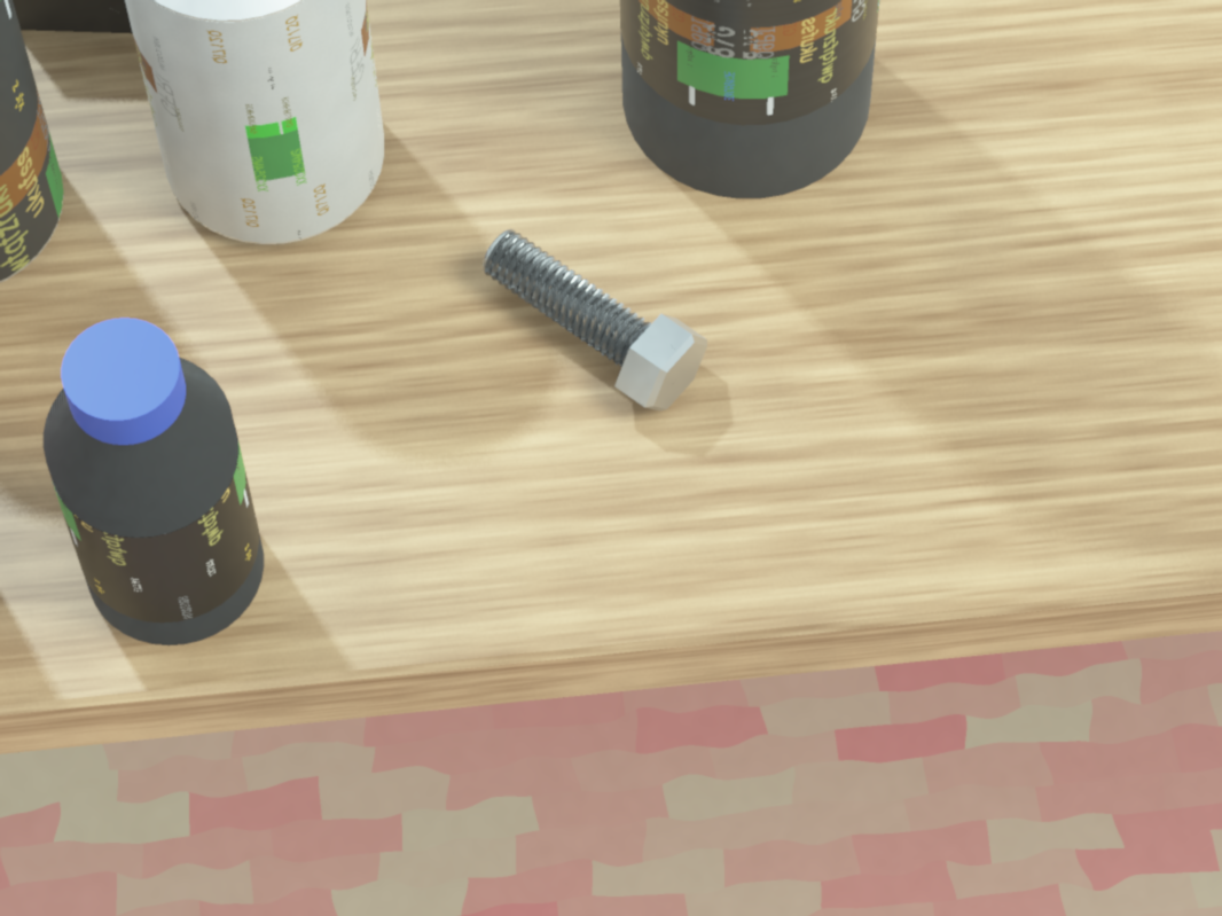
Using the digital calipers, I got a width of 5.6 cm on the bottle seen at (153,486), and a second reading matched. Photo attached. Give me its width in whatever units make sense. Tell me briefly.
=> 5.6 cm wide.
